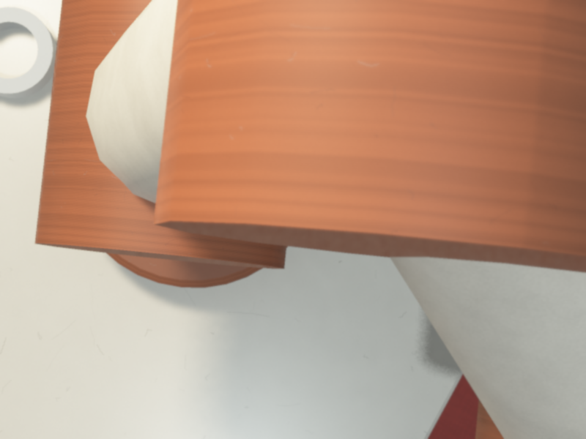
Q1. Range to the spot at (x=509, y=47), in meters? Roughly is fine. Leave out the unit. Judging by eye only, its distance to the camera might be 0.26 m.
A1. 0.23

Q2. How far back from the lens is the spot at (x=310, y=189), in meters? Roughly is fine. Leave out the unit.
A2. 0.23

